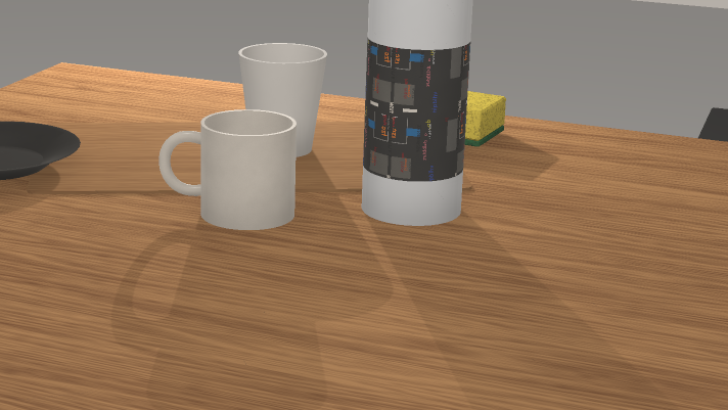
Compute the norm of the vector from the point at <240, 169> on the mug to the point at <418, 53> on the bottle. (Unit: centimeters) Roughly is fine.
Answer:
approx. 18 centimetres
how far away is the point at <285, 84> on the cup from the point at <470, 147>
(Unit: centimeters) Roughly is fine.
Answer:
approx. 22 centimetres
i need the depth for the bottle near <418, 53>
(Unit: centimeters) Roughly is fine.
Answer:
approx. 122 centimetres
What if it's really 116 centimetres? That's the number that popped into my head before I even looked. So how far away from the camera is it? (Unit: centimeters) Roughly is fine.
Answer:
approx. 122 centimetres
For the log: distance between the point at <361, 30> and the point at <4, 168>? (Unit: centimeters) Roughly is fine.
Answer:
approx. 384 centimetres
